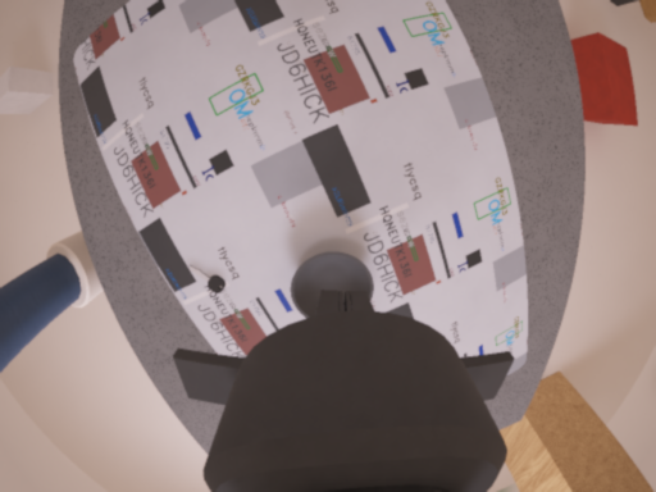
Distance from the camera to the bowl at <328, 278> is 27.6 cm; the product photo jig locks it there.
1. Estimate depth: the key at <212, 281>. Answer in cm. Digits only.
27.2
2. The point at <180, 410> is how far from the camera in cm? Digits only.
35
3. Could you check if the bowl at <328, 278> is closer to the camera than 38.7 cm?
Yes.
